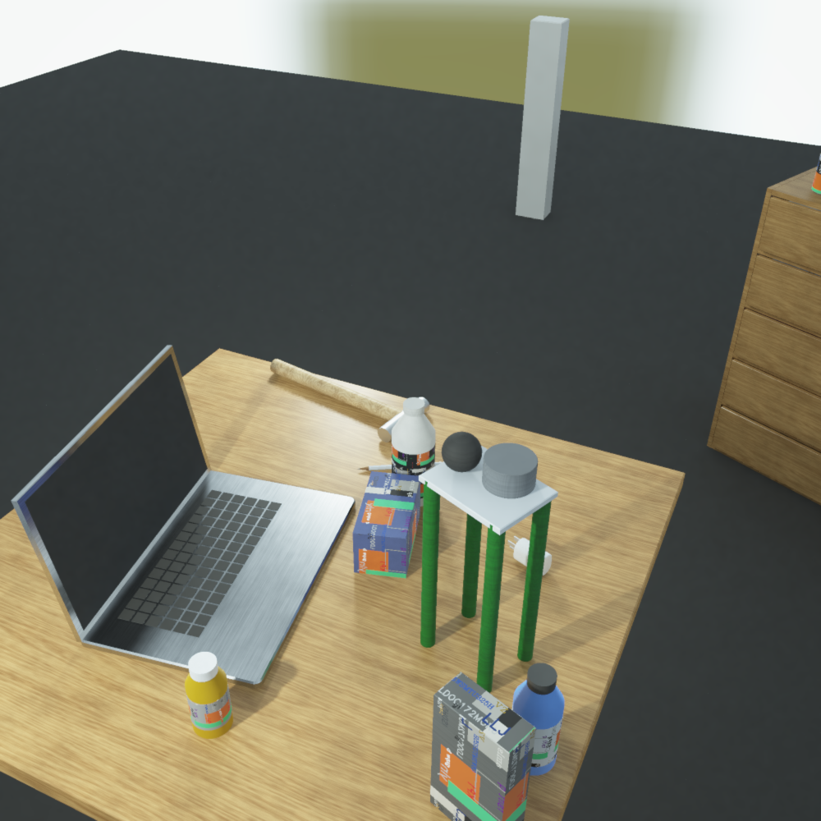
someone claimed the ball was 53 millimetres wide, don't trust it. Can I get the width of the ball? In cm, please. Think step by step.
Distance ≈ 97.6 cm
Edges: (442, 451), (481, 451)
Apparent size = 481 - 442 = 39 px
Focal length ≈ 920 px
Physical size = distance · apparent size / focal length = 97.6 · 39 / 920 = 4.1 cm
